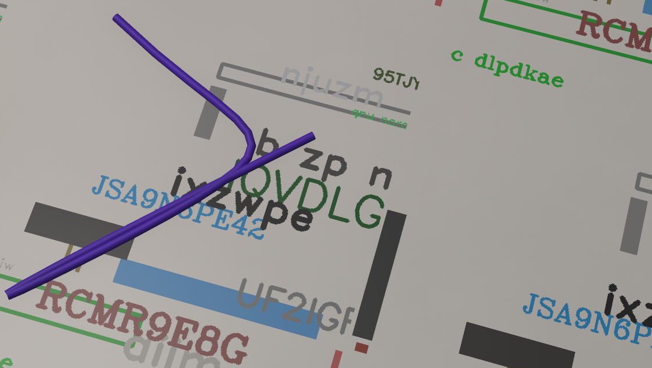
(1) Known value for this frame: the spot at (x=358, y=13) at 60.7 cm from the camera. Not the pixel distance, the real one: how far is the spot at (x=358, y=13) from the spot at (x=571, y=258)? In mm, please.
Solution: About 148 mm.
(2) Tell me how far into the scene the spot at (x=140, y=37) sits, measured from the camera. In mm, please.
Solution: About 595 mm.
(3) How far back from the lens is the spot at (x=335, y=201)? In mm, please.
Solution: About 571 mm.
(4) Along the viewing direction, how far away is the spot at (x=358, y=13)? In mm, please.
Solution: 607 mm.
